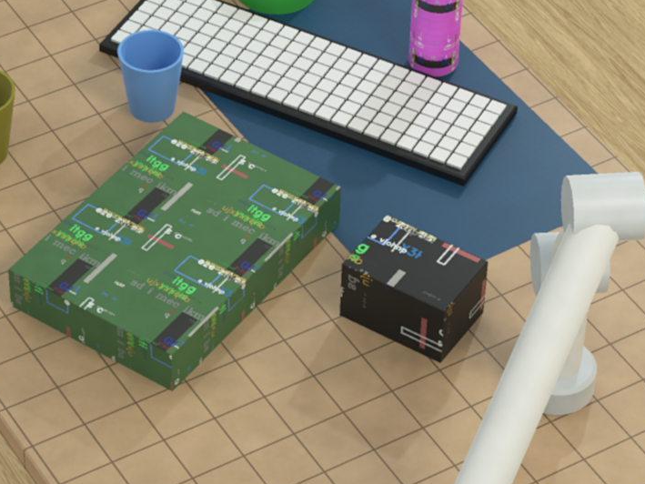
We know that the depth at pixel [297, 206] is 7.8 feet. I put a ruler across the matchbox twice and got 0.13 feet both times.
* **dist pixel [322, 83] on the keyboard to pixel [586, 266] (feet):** 1.9
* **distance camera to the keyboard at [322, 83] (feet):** 8.3
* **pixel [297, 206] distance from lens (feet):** 7.8
